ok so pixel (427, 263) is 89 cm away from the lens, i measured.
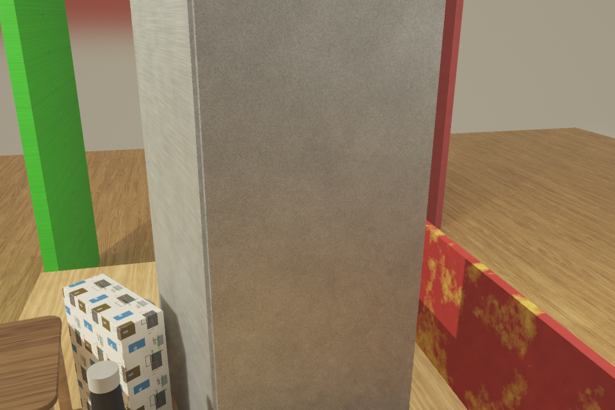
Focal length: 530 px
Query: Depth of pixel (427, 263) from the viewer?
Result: 89 cm
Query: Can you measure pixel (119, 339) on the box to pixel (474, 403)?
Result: About 54.3 cm
